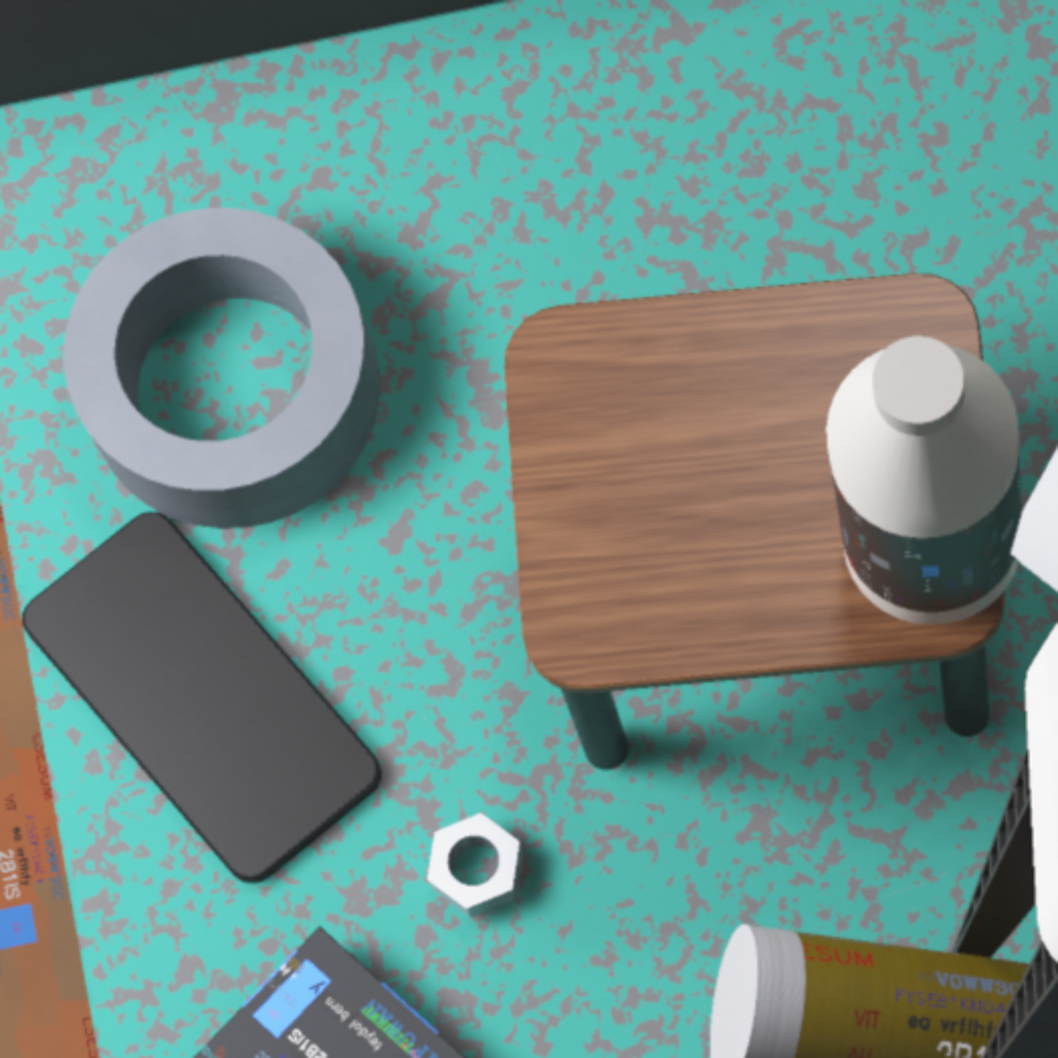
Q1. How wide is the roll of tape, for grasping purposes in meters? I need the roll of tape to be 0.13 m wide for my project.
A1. 0.11 m

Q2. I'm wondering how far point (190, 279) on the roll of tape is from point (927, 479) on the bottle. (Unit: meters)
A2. 0.41 m

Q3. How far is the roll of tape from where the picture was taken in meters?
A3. 1.91 m

